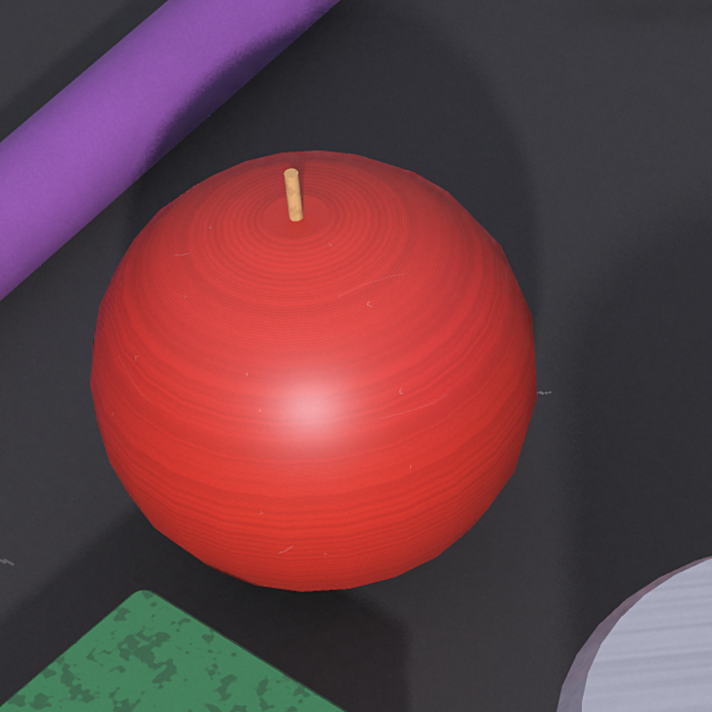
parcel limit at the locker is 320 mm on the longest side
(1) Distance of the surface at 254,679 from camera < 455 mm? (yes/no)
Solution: No
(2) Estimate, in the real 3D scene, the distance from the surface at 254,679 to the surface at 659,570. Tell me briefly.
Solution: The distance is about 95 mm.
